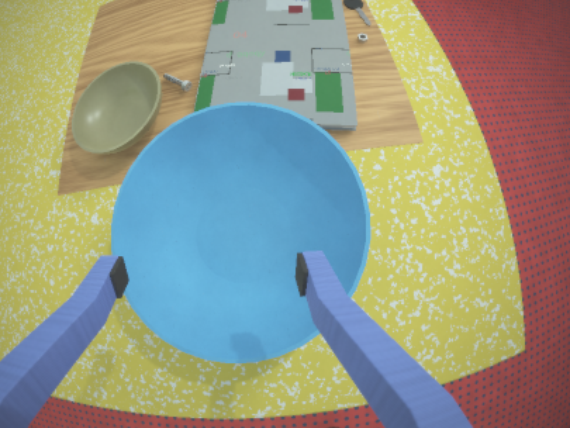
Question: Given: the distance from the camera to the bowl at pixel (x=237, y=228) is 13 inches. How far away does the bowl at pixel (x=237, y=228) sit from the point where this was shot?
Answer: 13 inches

